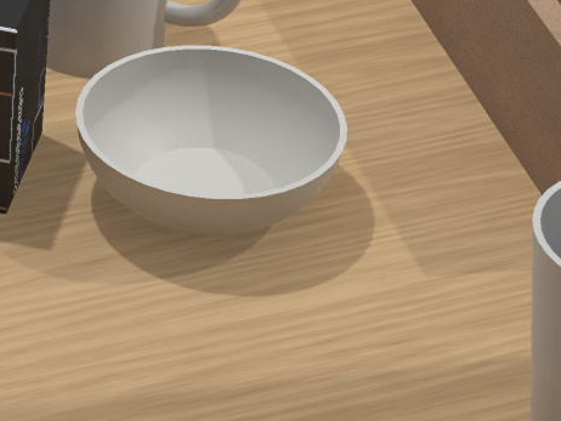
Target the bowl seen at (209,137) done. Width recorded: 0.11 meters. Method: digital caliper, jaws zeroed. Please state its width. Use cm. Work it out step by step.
Real size ~ 11.0 cm (your figure)
No estimate is needed, so the answer is 11.0 cm.
